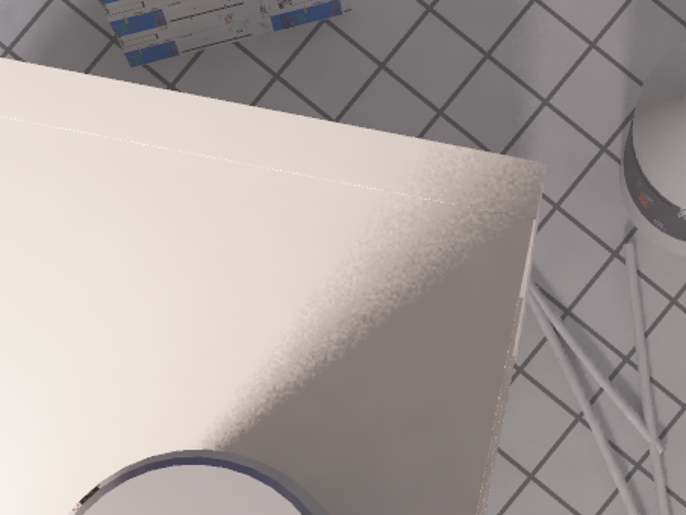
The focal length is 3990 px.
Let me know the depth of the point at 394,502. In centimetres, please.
109

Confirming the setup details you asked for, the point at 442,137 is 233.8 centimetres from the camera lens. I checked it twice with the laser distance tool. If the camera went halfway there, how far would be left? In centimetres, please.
116.9

